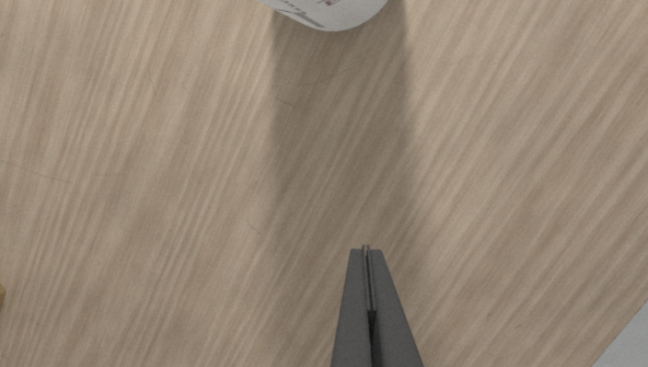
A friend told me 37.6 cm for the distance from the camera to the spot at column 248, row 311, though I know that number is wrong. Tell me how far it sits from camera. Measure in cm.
30.1 cm
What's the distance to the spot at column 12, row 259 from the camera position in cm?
33.6 cm
